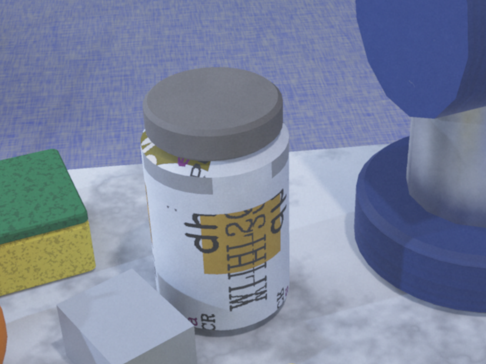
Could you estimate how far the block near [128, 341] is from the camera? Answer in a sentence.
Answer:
The block near [128, 341] sits about 37 centimetres away.
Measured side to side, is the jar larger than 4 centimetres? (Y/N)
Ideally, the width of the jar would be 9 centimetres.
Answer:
Y
